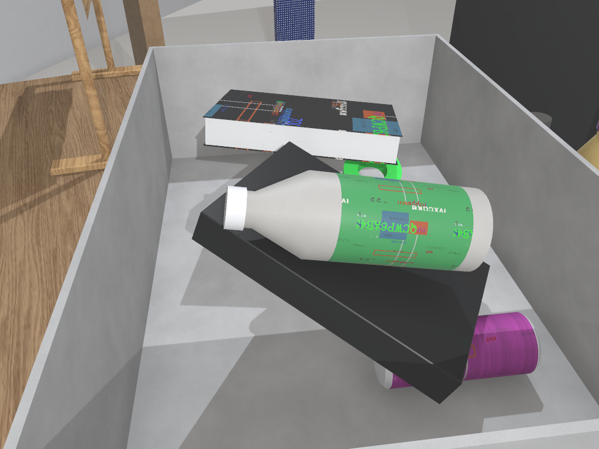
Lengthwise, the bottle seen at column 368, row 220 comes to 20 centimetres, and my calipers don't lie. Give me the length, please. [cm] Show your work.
Real size ≈ 20.0 cm (your figure)
So the length is 20.0 cm.
